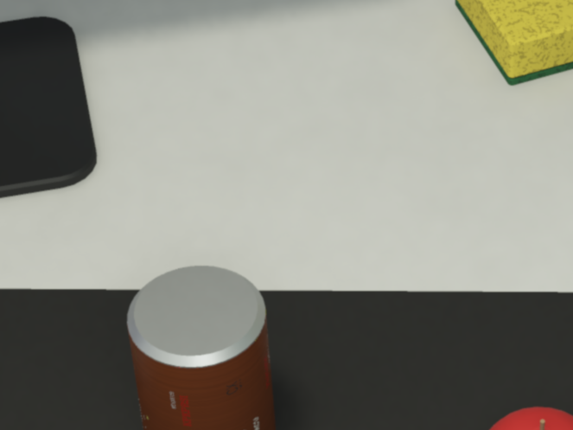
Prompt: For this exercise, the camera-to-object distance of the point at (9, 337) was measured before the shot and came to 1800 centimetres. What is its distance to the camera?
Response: That 1800 centimetres doesn't fit this picture. I'd estimate 126.8 centimetres.

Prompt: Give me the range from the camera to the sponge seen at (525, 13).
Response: 140.5 centimetres.

